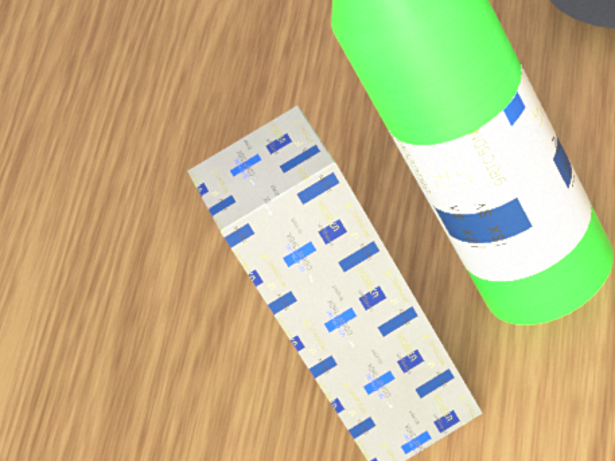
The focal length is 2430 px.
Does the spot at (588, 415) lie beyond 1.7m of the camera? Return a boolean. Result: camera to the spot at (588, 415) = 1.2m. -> False
